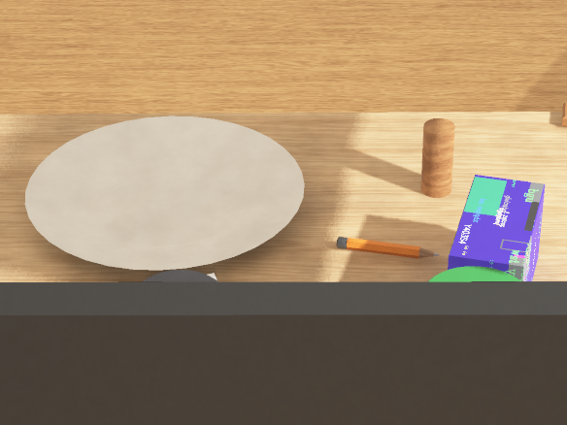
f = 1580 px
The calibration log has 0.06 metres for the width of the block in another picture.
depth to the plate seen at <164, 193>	1.47 metres.
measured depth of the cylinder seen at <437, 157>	1.44 metres.
